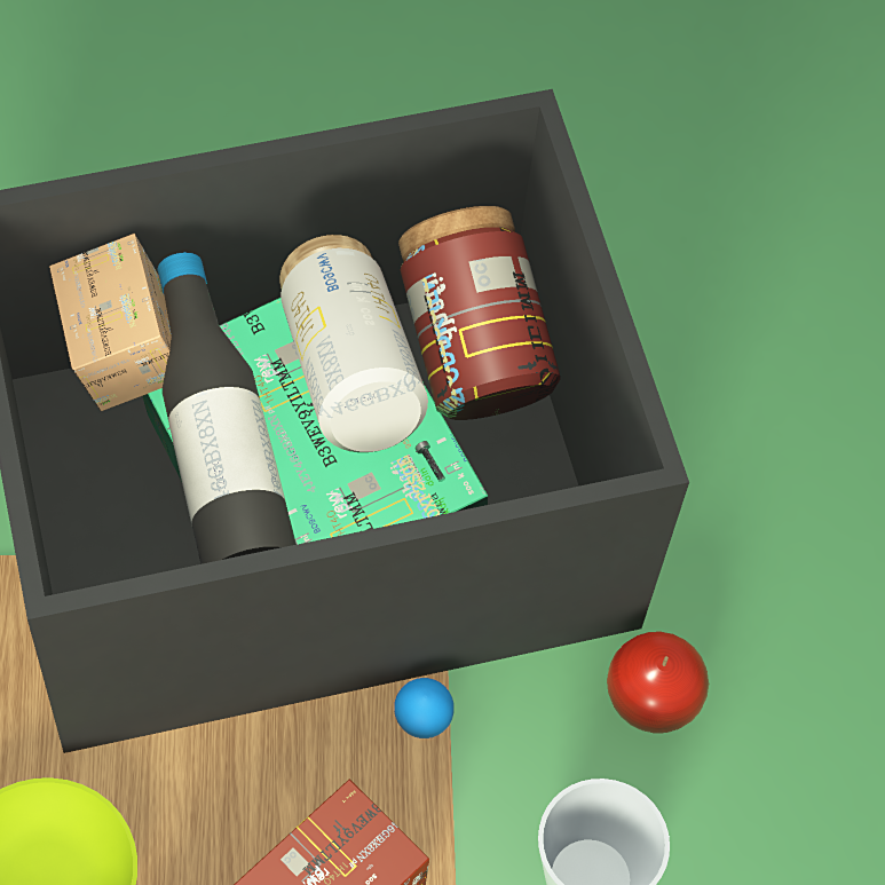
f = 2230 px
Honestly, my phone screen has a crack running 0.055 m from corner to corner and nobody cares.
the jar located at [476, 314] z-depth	1.4 m
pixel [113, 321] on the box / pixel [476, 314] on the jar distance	0.2 m
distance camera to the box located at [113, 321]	1.4 m
